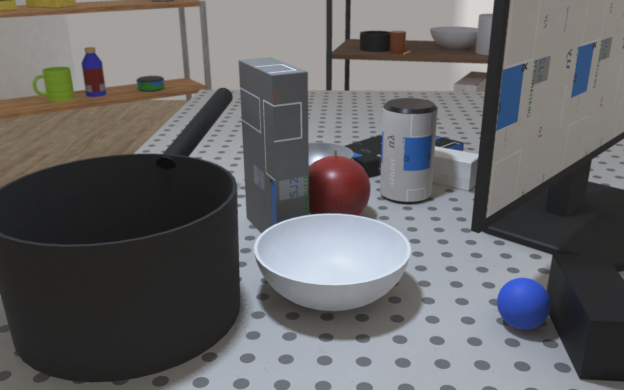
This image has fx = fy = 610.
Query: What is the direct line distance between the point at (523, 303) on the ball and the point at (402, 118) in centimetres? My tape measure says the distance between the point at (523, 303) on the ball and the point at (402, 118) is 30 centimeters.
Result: 30 centimeters.
